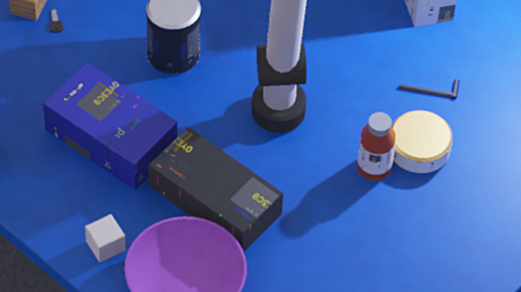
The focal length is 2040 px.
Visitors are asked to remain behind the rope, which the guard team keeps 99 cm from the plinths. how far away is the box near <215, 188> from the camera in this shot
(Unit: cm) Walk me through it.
Real size ≈ 9.2 cm
Edges: (195, 217), (235, 160)
Size in pixels = √((235 − 195)² + (217 − 160)²) = 70 px
Depth = focal length × real size / size in pixels = 2040 × 9.2 / 70 = 268.1 cm
